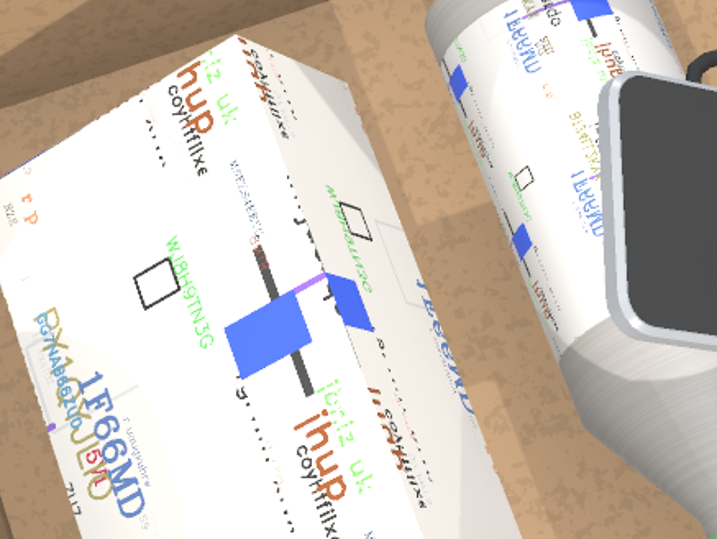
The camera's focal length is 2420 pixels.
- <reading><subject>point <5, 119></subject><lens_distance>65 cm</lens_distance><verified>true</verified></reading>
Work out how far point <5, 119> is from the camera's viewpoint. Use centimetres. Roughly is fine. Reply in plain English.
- The camera is 65 cm from point <5, 119>.
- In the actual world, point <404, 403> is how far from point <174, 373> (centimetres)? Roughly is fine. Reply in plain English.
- 5 cm
